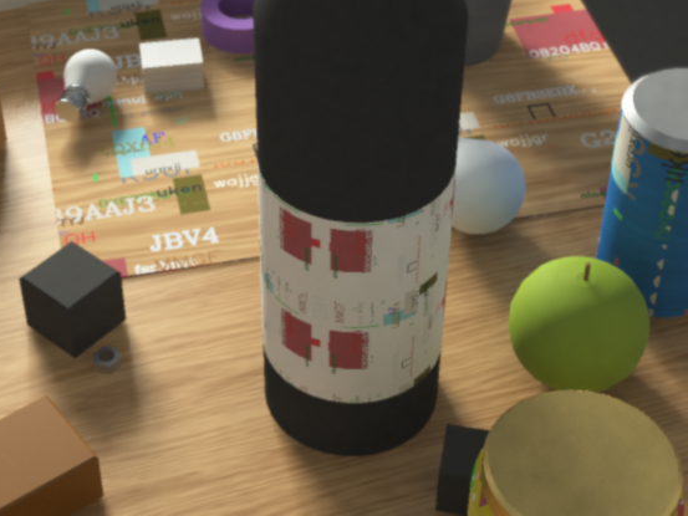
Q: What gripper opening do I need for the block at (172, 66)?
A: ~37 millimetres.
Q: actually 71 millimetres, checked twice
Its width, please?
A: 71 millimetres.
